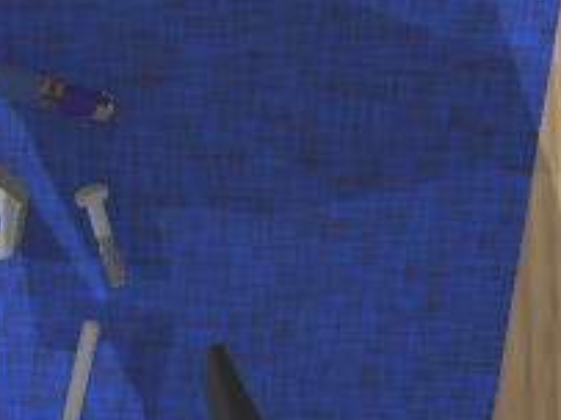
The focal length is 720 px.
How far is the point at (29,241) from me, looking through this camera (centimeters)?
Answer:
25 centimetres.
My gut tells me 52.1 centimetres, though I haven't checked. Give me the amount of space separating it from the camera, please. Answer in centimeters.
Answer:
25 centimetres.
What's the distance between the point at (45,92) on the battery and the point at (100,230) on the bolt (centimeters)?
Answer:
5.2 centimetres.
